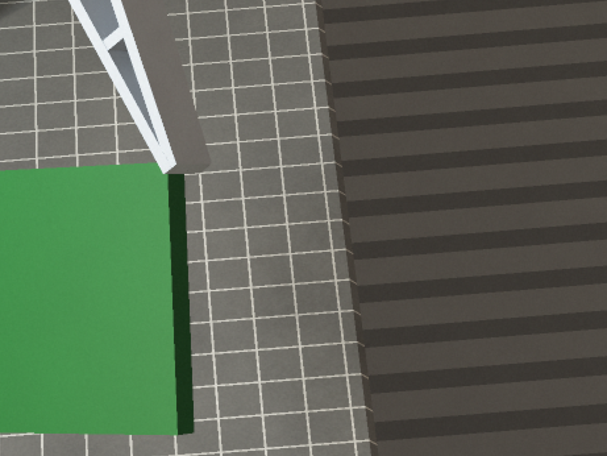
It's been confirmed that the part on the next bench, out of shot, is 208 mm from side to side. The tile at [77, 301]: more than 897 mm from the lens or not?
no

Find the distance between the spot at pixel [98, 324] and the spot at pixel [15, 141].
~272 mm

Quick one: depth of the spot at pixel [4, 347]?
~618 mm

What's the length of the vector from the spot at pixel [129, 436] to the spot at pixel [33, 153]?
~113 mm

